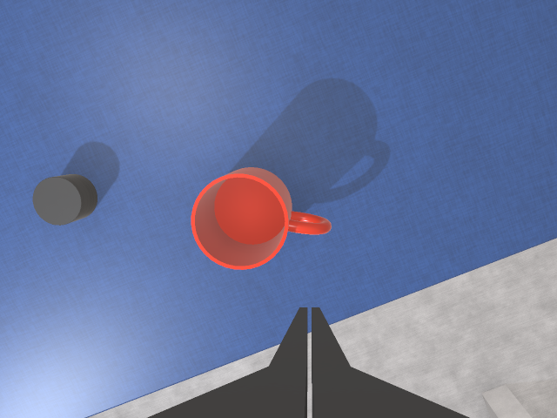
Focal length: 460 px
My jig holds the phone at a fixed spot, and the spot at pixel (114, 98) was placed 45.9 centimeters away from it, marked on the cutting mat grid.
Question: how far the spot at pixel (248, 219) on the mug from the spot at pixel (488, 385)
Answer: Roughly 128.5 centimeters

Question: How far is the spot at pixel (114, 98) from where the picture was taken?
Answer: 45.9 centimeters

